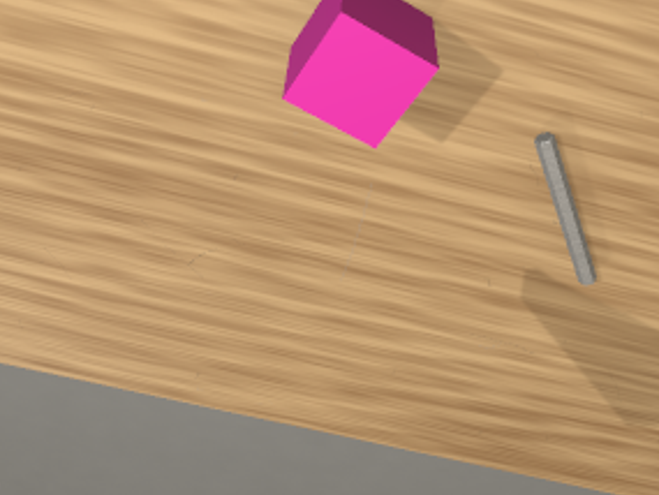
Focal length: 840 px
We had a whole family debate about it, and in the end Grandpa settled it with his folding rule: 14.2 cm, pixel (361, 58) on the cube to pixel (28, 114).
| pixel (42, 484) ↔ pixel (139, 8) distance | 209.4 cm |
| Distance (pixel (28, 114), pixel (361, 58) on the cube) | 14.2 cm |
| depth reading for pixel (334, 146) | 32.5 cm |
